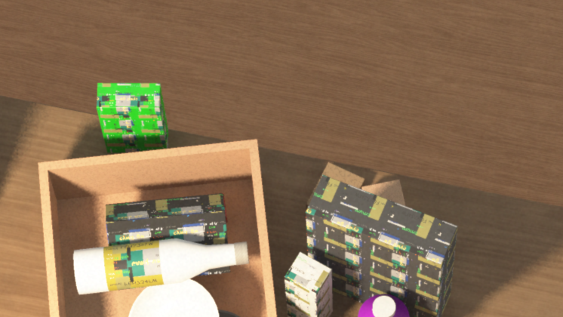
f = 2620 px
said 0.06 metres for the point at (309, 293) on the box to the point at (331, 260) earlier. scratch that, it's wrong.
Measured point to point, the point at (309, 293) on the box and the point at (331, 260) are 0.07 metres apart.
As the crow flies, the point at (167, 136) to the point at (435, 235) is 0.52 metres.
